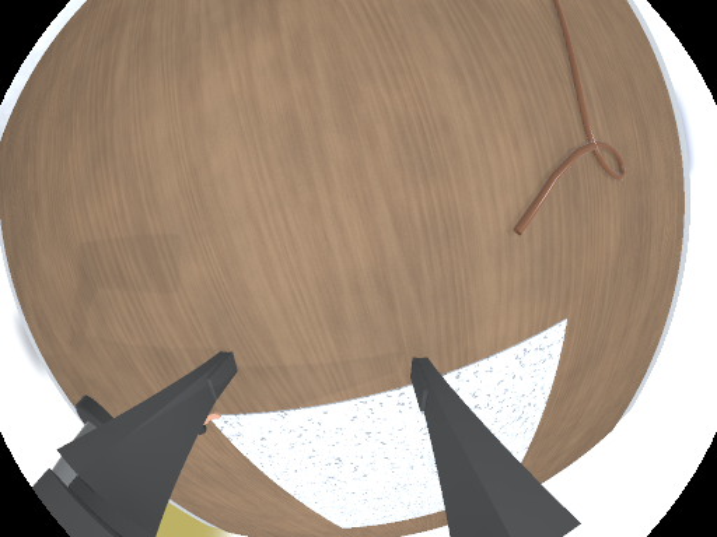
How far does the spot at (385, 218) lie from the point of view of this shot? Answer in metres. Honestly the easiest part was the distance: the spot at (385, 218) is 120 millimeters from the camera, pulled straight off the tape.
No need to estimate: it's 0.12m.

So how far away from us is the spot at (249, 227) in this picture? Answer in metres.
Depth: 0.117m.

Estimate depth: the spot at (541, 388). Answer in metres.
The camera is 0.17m from the spot at (541, 388).

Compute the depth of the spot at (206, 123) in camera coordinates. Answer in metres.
That's 0.098m.

